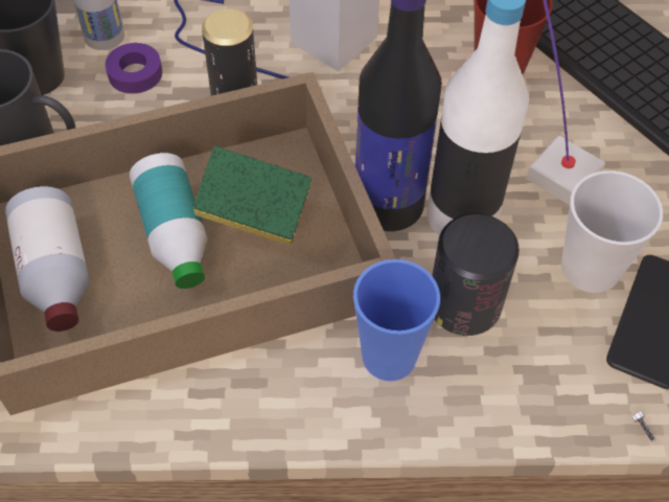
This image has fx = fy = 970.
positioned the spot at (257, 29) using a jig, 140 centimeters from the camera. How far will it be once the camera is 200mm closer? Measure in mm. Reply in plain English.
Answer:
That comes to 1200mm.
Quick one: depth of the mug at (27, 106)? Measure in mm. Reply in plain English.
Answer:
It's 1168mm away.
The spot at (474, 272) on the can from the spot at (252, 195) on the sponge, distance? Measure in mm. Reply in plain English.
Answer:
I get 271mm.
